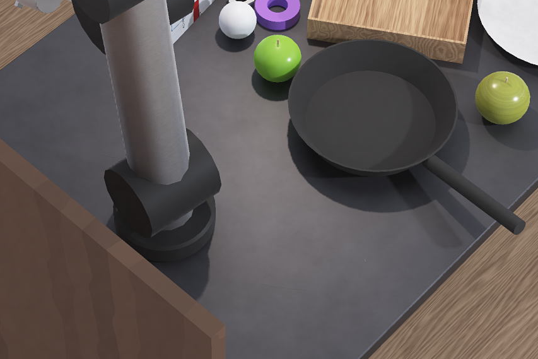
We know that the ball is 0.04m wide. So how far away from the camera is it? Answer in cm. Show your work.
Actual span ≈ 4.0 cm, as given
Opposite edges: (219, 20), (255, 20)
Span in pixels = 255 - 219 = 36 px
Focal length ≈ 1470 px
Distance = focal length * actual span / span in pixels = 1470 * 4.0 / 36 = 163.3 cm
